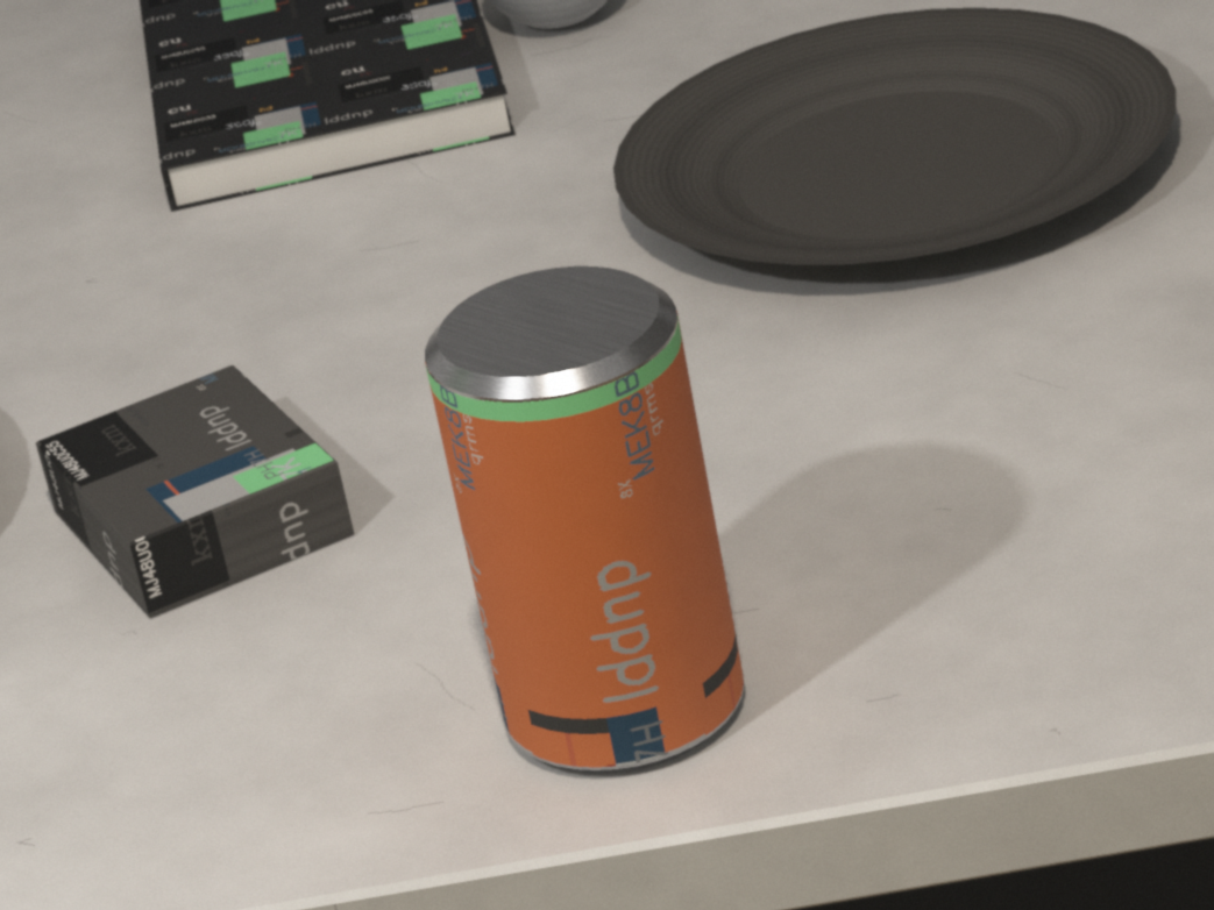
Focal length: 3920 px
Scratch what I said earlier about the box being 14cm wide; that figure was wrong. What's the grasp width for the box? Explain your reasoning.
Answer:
Depth ≈ 117.9 cm
Edge pixels: (77, 536), (315, 441)
Span in the image = √((315 − 77)² + (536 − 441)²) = 256 px
Real span = depth × span in the image ÷ focal length = 117.9 × 256 ÷ 3920 = 7.7 cm
